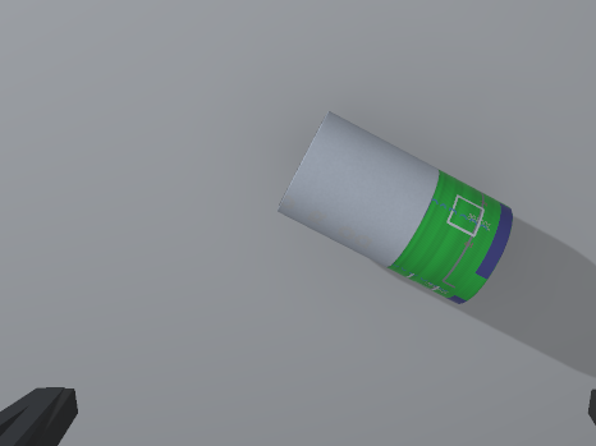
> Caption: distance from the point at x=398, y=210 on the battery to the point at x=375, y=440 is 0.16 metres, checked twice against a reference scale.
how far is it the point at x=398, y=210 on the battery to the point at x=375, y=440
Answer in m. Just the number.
0.16
